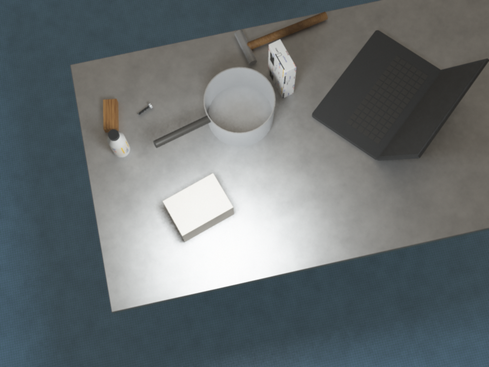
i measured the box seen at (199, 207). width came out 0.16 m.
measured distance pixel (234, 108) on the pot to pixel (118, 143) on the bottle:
0.36 m.
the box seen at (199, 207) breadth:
0.16 m.
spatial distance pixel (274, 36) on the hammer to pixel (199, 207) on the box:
0.59 m.
